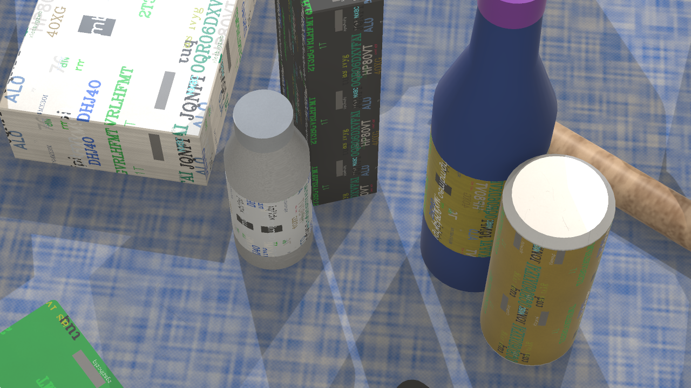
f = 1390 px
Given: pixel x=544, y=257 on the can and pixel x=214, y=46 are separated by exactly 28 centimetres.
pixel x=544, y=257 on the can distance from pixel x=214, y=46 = 28 centimetres.
